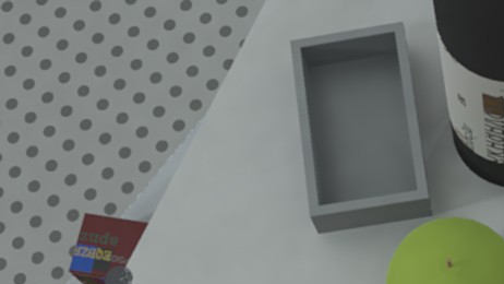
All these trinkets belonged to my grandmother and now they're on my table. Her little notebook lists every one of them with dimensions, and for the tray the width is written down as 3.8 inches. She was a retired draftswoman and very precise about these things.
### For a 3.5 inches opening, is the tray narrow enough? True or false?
false

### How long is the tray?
6.5 inches

